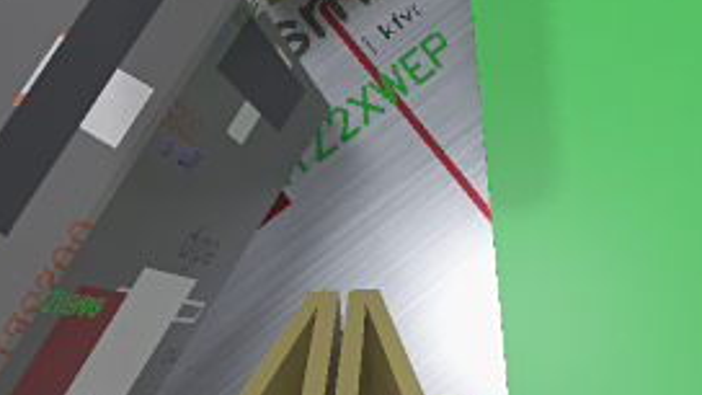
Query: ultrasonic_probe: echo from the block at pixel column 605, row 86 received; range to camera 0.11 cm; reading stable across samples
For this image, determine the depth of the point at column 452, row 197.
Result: 0.152 metres
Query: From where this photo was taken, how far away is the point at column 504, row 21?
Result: 0.117 metres
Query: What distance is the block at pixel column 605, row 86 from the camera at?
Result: About 0.114 metres, going by the photo. Is 0.11 cm a typo?
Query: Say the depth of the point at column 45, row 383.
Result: 0.114 metres
